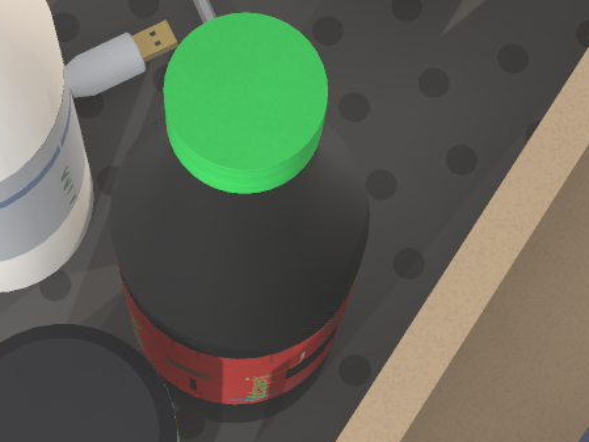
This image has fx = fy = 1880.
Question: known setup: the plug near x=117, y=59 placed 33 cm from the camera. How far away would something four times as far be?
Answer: 132 cm.

